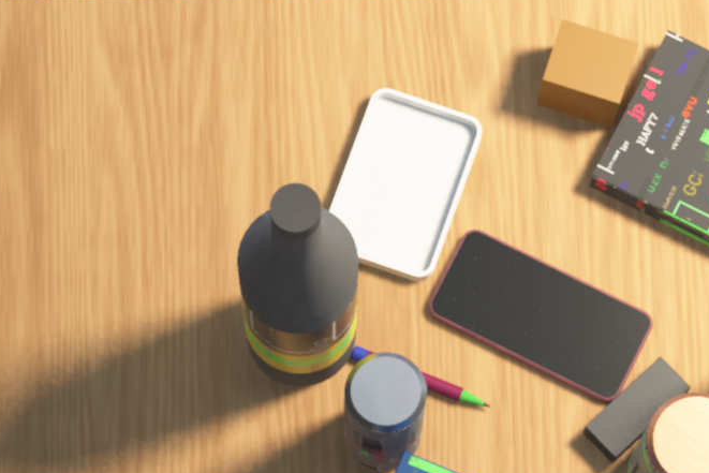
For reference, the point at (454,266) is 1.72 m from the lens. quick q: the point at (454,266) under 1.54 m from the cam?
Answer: no
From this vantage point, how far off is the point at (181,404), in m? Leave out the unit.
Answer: 1.7
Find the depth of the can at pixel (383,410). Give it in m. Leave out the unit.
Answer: 1.57
